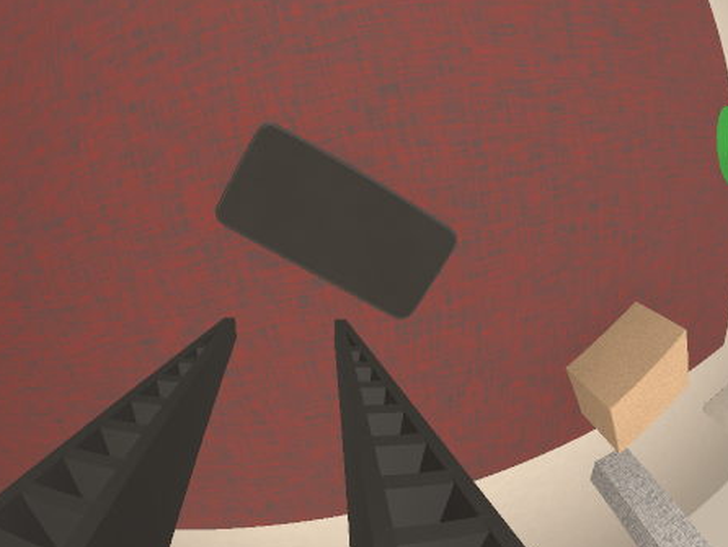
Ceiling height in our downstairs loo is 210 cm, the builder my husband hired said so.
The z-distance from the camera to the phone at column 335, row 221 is 22.2 cm.
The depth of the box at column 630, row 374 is 23.9 cm.
